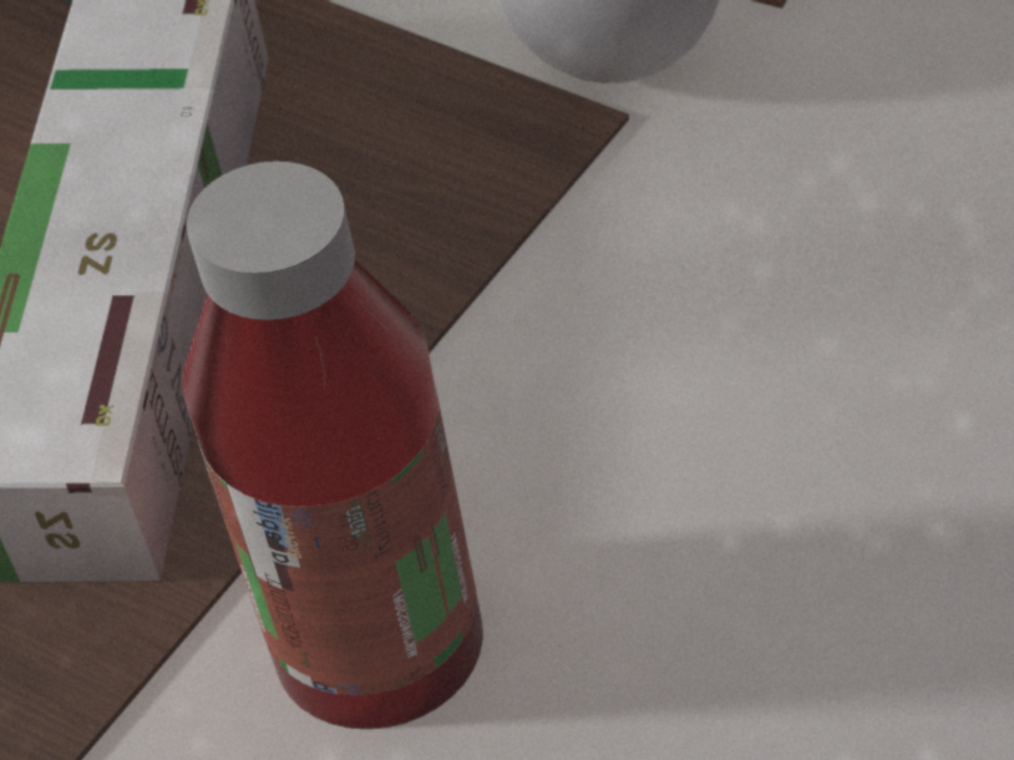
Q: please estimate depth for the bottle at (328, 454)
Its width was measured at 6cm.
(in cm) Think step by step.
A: Actual span = 6.0 cm (given)
Endpoints: (211, 482), (438, 406)
Span in pixels = sqrt((438 - 211)^2 + (482 - 406)^2) = 239 px
Focal length: about 2230 px
Distance = focal length * actual span / span in pixels = 2230 * 6.0 / 239 = 56.0 cm
